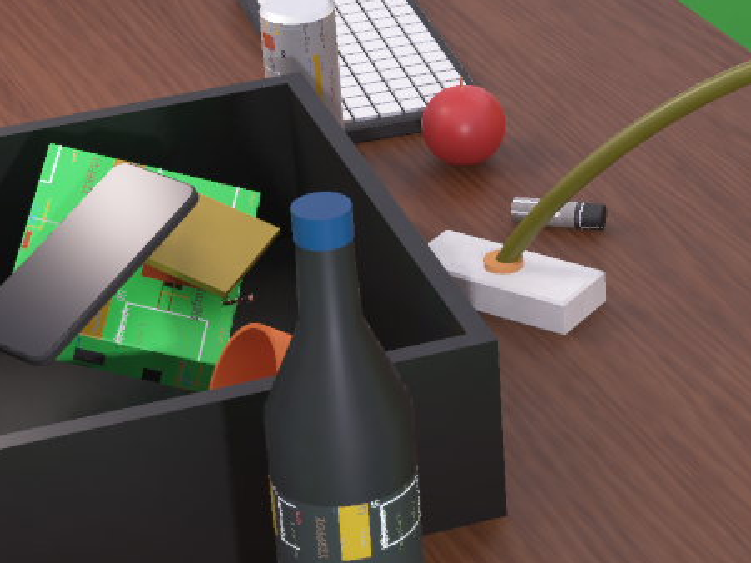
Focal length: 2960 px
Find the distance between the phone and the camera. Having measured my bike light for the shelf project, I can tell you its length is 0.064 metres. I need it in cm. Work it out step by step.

Physical size ≈ 15.1 cm
Edges: (1, 350), (165, 175)
Apparent size = √((165 - 1)² + (350 - 175)²) = 240 px
Distance from the camera = focal length · physical size / apparent size = 2960 · 15.1 / 240 = 186.2 cm
